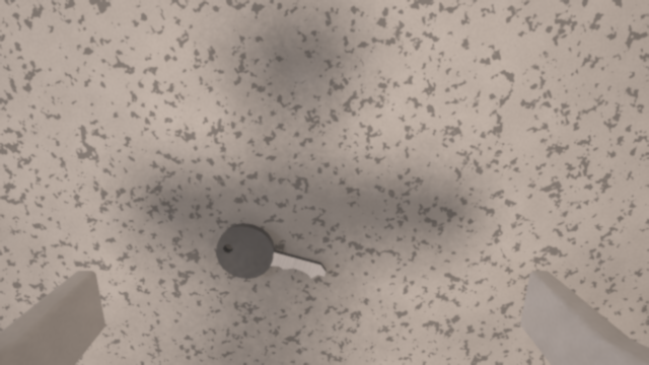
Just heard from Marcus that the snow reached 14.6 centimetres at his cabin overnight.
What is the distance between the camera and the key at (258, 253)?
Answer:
I'd say 16.6 centimetres.
